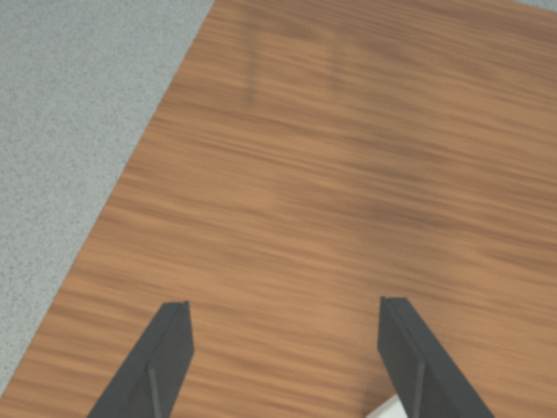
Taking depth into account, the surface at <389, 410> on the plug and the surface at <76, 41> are 196.6 cm apart.
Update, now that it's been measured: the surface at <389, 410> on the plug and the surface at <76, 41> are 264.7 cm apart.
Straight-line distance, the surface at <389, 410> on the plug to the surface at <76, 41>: 264.7 cm.
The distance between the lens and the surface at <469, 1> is 61.8 cm.
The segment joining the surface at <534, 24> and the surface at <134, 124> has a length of 183.3 cm.
